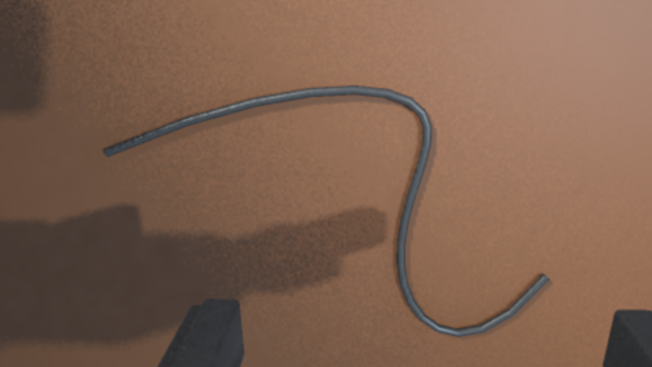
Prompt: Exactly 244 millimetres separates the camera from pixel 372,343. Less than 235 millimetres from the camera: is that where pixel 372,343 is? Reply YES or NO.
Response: NO

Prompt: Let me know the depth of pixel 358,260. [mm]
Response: 228 millimetres

